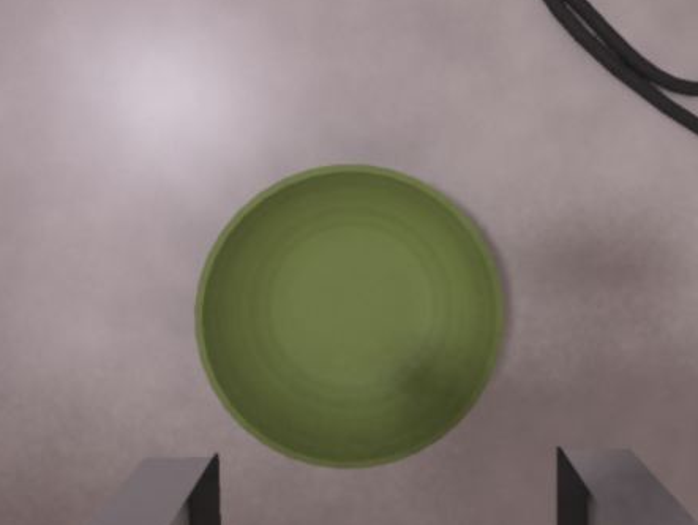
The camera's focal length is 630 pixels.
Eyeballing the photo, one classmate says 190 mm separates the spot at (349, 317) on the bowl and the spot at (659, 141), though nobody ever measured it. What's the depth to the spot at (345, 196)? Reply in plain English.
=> The z-distance from the camera to the spot at (345, 196) is 265 mm.
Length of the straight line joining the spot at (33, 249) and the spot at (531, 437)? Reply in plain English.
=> As the crow flies, the spot at (33, 249) to the spot at (531, 437) is 237 mm.
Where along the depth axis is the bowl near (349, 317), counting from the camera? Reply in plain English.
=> The z-distance from the camera to the bowl near (349, 317) is 281 mm.
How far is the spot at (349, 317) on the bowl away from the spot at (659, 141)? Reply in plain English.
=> The Euclidean distance from the spot at (349, 317) on the bowl to the spot at (659, 141) measures 160 mm.
